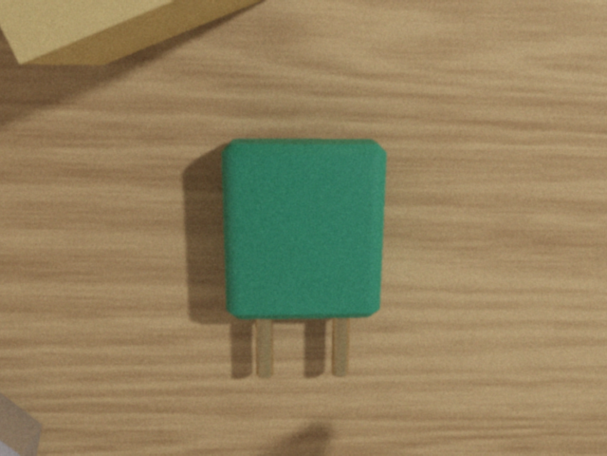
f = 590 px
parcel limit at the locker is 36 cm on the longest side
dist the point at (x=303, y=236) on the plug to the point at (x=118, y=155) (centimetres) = 5
